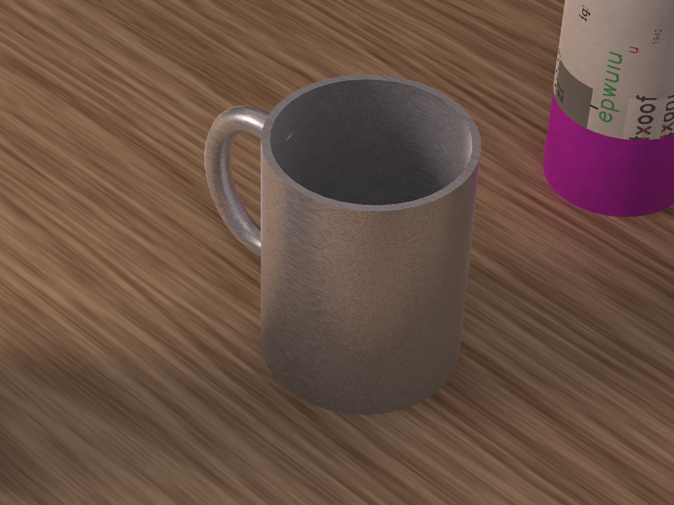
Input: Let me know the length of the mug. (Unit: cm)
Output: 12.2 centimeters or so.
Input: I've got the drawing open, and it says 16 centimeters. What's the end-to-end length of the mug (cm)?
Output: It's 16 centimeters.
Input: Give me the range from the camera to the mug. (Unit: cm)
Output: That's 78.3 centimeters.
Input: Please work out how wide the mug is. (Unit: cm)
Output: 10.6 centimeters wide.
